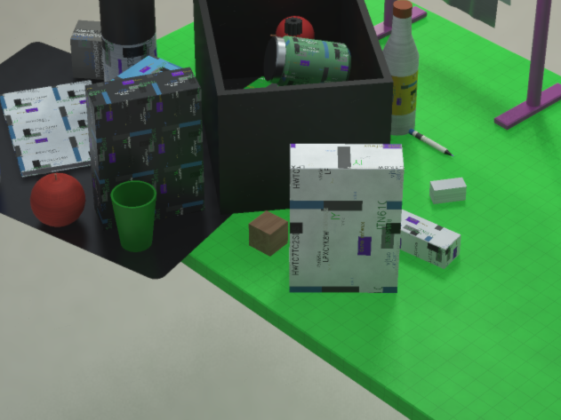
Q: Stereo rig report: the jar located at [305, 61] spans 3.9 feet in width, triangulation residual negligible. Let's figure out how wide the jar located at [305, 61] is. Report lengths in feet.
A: 3.9 feet can't be right. It looks like about 0.2 feet.
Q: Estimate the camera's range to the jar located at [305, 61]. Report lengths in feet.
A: About 8.4 feet.
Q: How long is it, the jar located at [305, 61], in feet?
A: It measures roughly 0.4 feet.
